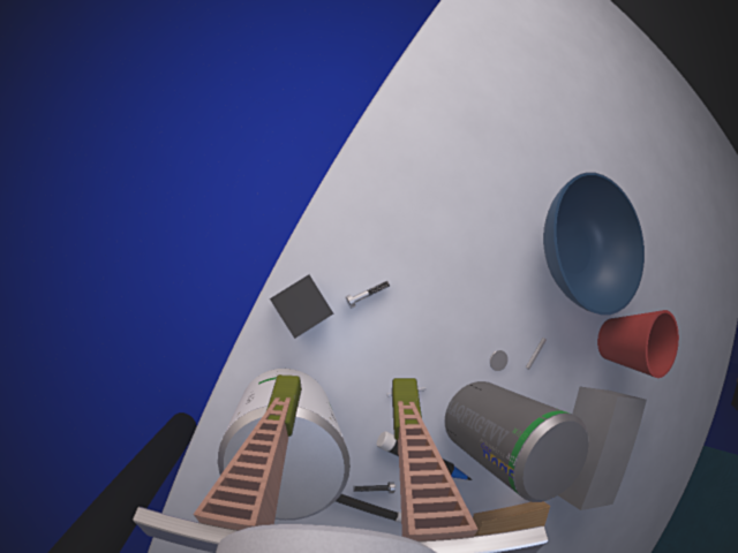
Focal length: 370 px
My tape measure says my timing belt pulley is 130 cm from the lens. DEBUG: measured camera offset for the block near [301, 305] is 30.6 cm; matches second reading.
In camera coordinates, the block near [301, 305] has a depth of 30.6 cm.
